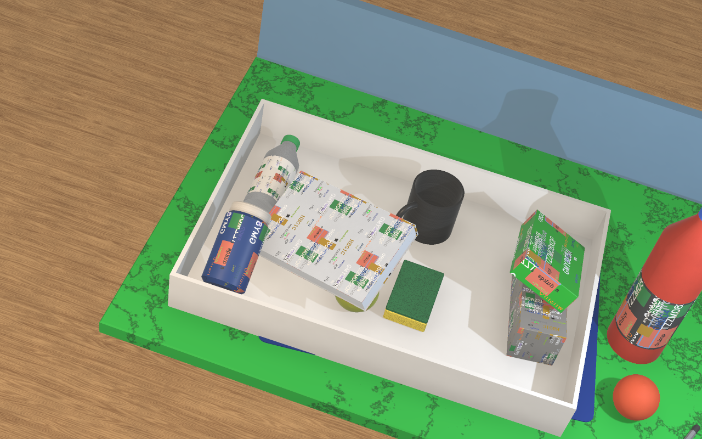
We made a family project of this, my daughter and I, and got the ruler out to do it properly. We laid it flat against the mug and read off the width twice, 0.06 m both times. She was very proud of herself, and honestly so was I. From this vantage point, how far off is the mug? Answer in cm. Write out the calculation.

Actual size ≈ 6.0 cm (your figure)
Edge pixels: (410, 195), (455, 218)
Size in the image = √((455 − 410)² + (218 − 195)²) = 51 px
Focal length ≈ 1120 px
Depth = focal length × actual size ÷ size in the image = 1120 × 6.0 ÷ 51 = 131.8 cm
